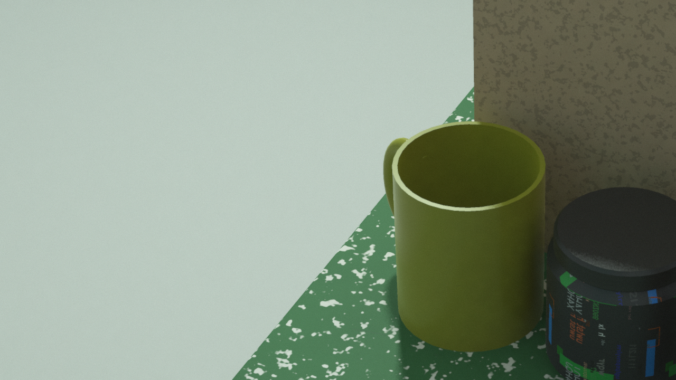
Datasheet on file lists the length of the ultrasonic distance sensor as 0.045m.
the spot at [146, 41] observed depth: 2.885m
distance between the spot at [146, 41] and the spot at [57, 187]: 0.354m
